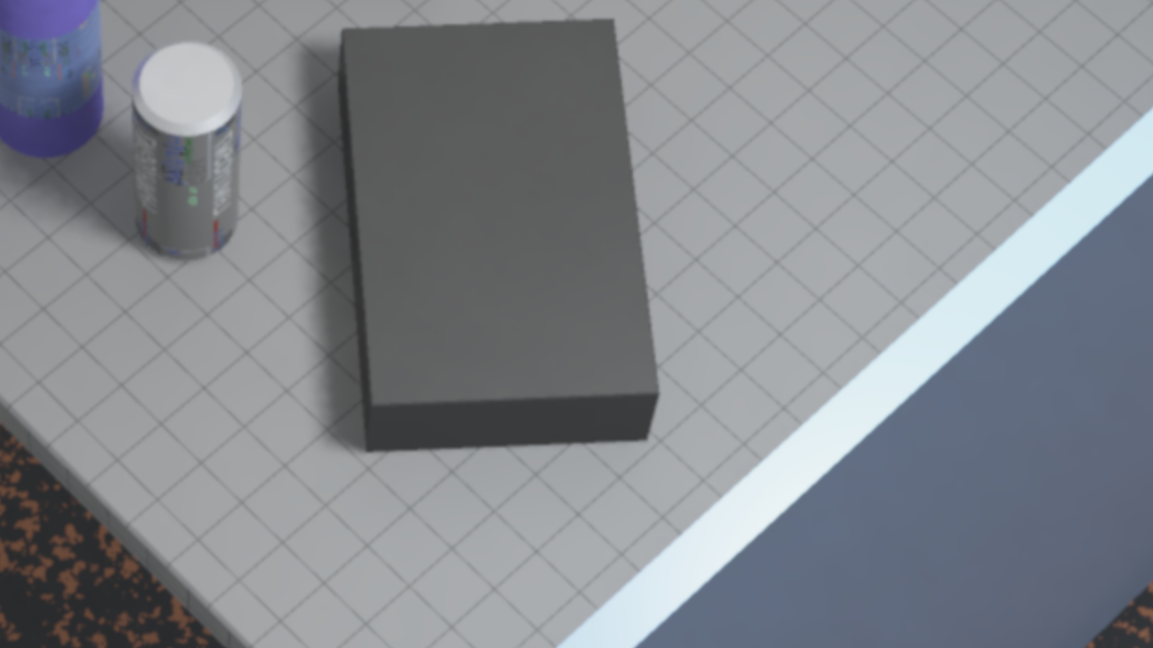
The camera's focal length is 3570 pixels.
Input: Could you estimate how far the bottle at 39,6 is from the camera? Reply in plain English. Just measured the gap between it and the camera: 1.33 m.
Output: The scene depth at the bottle at 39,6 is 1.33 m.
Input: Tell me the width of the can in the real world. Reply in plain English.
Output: In reality, the can is 0.04 m wide.
